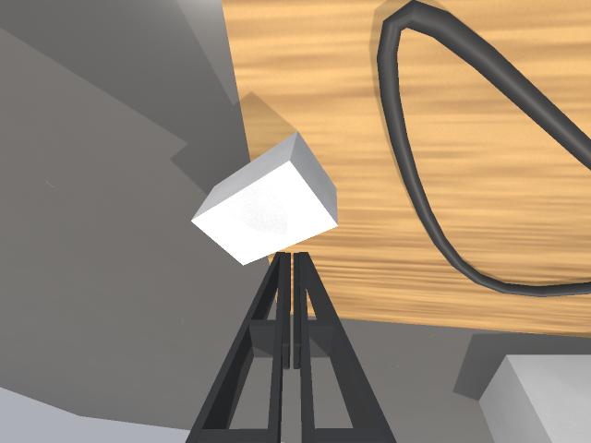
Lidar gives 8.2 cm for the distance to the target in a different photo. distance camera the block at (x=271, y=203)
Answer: approx. 8.8 cm
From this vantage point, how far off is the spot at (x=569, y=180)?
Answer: approx. 9.7 cm
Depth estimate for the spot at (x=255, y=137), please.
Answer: approx. 10 cm
